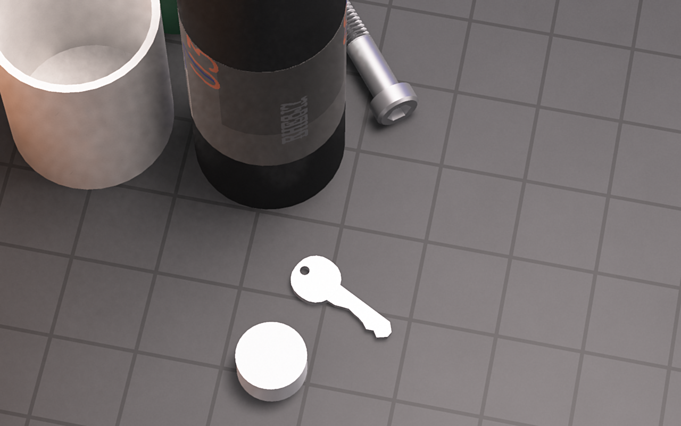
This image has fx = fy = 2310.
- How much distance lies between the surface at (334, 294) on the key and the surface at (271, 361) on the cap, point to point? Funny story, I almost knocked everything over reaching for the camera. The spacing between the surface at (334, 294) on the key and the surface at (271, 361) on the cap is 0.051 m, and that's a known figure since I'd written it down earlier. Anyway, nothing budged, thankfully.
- 0.051 m
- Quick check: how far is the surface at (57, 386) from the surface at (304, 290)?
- 0.125 m
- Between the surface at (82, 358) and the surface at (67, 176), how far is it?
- 0.09 m
